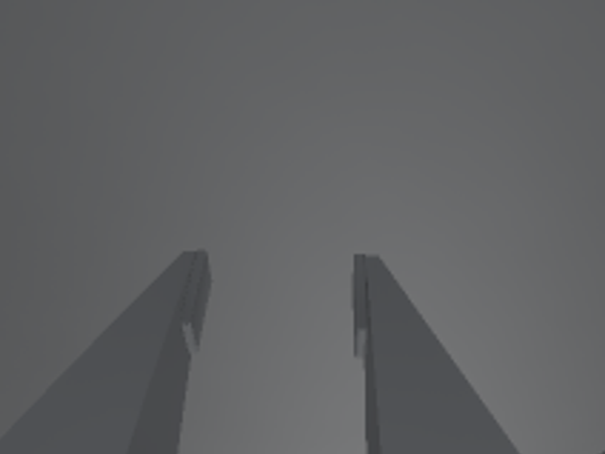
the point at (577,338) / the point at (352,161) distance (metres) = 0.293
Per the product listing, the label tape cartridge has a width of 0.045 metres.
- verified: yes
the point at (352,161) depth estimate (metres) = 0.394
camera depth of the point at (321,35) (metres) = 0.338
